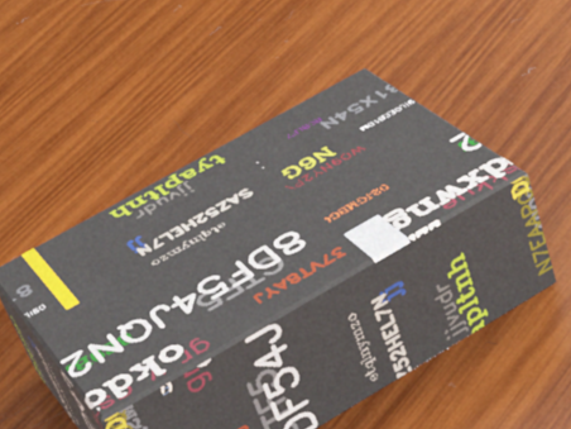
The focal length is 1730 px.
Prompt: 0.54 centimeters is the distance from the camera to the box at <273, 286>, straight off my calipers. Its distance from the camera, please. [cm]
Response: Roughly 35.9 centimeters. The 0.54 centimeters figure must have the wrong number or unit.

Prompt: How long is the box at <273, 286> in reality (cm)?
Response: Estimated 11 centimeters.

